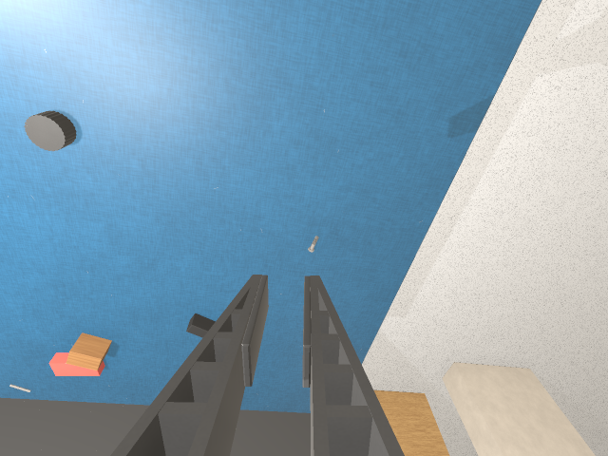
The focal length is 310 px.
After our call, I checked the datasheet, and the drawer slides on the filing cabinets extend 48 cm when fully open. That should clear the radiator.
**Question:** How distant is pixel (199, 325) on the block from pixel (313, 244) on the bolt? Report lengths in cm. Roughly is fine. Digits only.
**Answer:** 22

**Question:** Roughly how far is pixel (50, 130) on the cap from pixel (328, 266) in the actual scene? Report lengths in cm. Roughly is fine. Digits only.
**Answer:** 35

